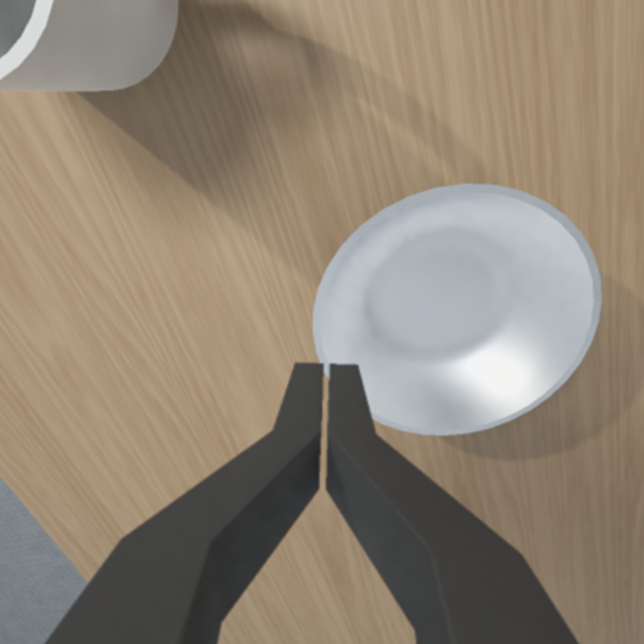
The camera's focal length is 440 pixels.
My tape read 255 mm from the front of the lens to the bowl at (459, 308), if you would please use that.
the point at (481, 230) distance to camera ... 228 mm.
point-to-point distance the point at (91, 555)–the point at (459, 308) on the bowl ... 364 mm.
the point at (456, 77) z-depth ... 202 mm.
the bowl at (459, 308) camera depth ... 255 mm.
